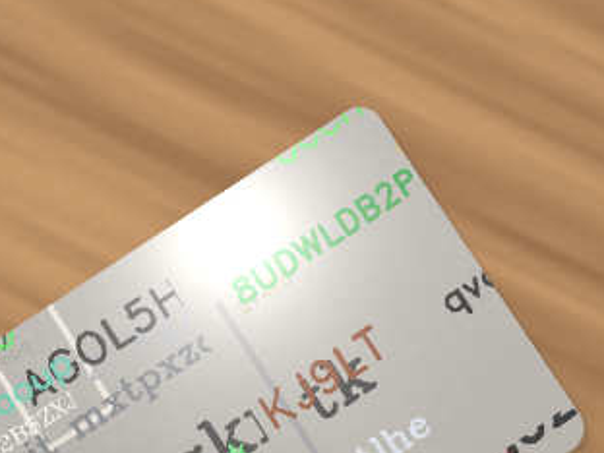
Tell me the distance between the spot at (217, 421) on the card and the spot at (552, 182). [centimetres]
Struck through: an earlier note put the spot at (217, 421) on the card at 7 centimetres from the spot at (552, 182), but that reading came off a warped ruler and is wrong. The distance from the spot at (217, 421) on the card to the spot at (552, 182) is 5 centimetres.
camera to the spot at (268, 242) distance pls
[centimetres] The spot at (268, 242) is at a depth of 14 centimetres.
